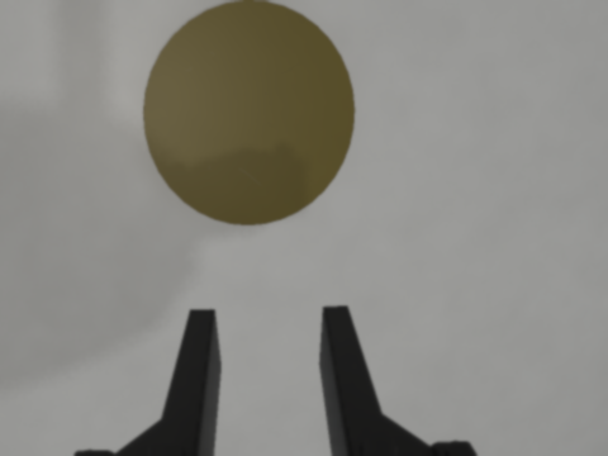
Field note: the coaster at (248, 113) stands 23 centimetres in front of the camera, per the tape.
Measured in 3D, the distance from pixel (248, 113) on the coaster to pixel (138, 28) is 6.4 centimetres.
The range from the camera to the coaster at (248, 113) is 23 centimetres.
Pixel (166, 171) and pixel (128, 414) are 14.8 centimetres apart.
